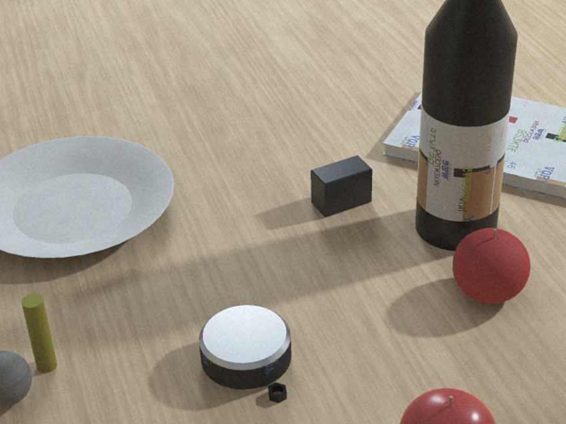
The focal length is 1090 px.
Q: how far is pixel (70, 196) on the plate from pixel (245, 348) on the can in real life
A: 0.355 m
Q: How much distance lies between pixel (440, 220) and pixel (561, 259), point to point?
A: 0.132 m
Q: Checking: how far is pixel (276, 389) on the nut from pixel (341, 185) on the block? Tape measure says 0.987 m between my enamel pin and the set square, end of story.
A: 0.28 m
